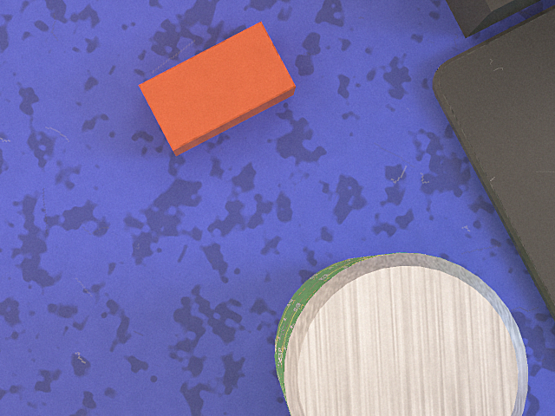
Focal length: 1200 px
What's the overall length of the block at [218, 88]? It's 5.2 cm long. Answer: 5.2 cm
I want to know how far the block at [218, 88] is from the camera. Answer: 45.3 cm
